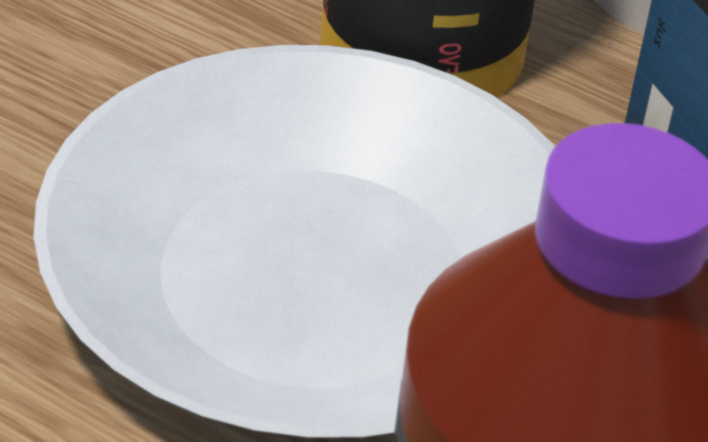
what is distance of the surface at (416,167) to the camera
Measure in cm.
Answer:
54.2 cm
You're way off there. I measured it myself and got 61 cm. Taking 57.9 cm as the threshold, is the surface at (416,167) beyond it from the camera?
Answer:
Yep
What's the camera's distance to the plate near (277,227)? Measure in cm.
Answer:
59.3 cm
